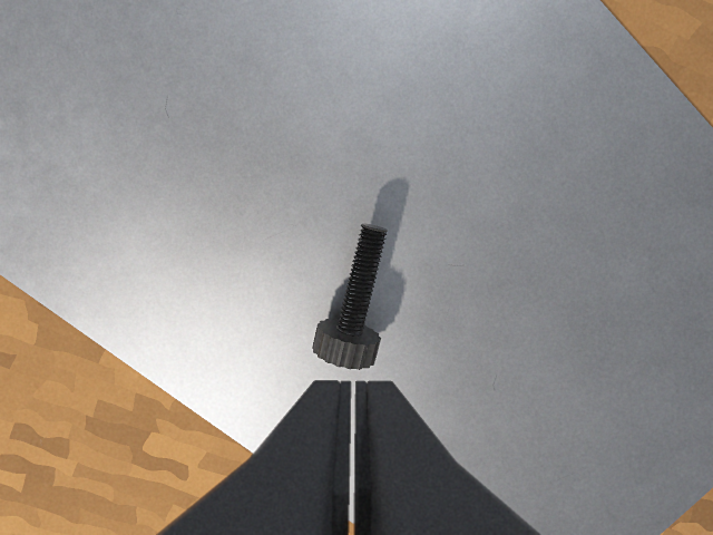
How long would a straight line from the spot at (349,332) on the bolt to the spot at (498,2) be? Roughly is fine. It comes to 6 inches.
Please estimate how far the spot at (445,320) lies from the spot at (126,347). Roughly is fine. Roughly 6 inches in a straight line.
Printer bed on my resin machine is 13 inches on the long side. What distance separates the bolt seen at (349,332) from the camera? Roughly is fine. Around 8 inches.
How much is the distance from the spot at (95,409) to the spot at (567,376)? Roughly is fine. Around 9 inches.
